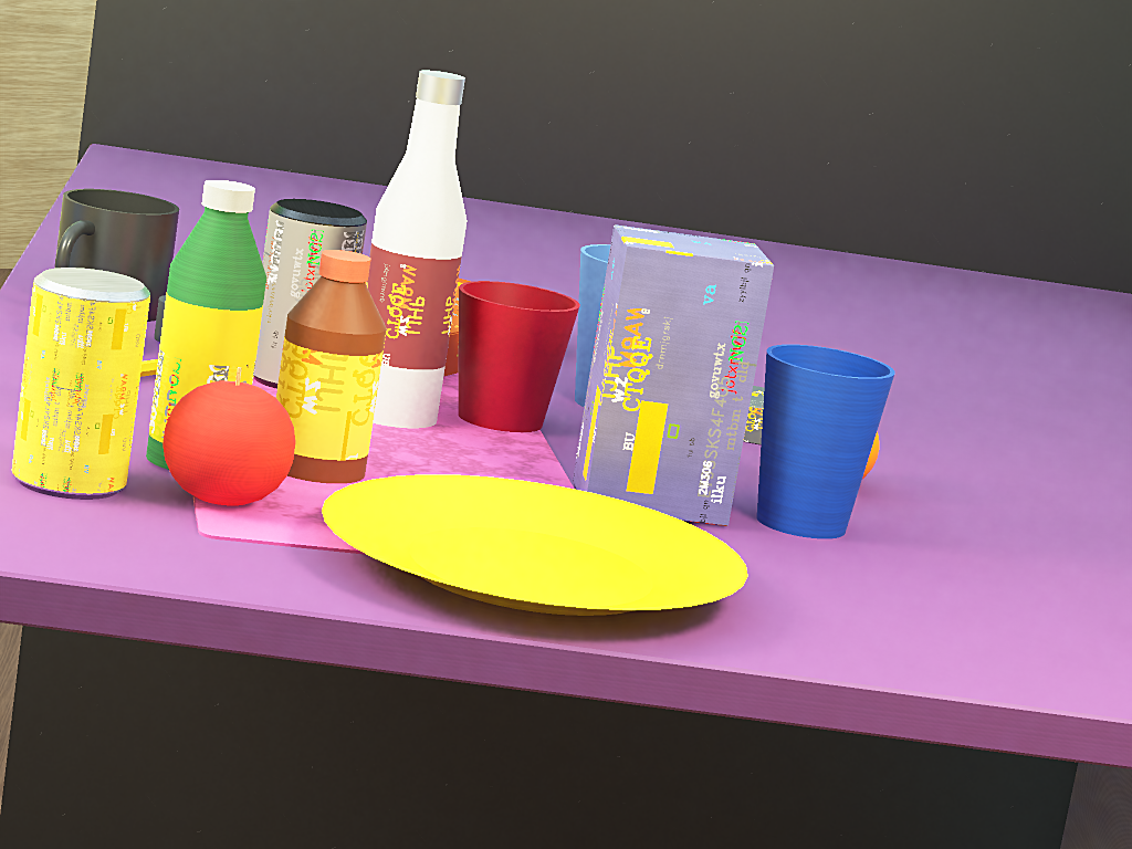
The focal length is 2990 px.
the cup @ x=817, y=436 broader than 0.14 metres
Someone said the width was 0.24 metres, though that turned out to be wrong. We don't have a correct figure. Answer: No.
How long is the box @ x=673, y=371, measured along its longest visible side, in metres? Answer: 0.17 metres.
